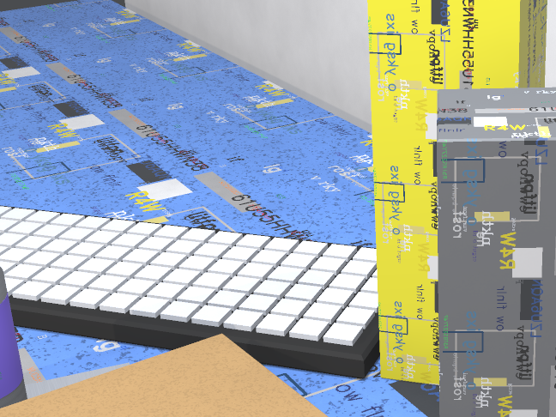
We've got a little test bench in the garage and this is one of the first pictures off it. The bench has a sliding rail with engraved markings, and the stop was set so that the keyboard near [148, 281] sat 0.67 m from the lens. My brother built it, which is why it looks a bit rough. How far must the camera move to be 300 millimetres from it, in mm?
370 millimetres.
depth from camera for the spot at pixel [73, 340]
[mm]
645 millimetres.
